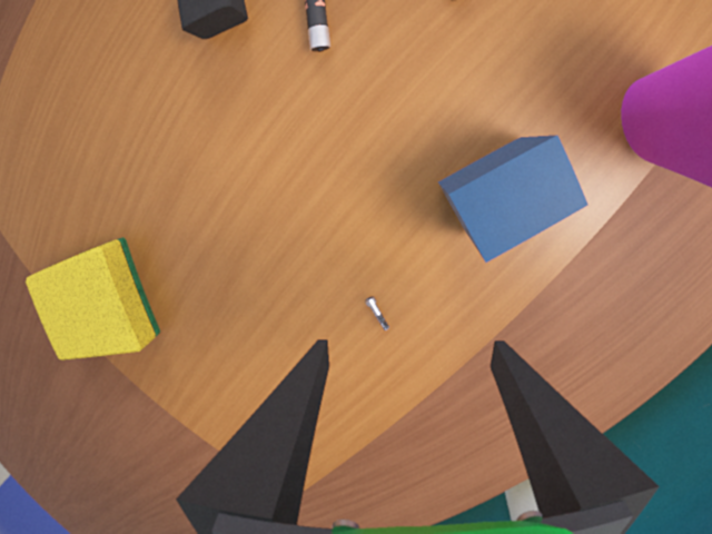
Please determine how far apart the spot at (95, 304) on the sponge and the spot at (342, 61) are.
I get 21.5 centimeters.

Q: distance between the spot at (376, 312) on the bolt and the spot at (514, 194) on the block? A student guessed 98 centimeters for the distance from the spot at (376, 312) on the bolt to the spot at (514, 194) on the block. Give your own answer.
10.4 centimeters

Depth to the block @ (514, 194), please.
That's 13.3 centimeters.

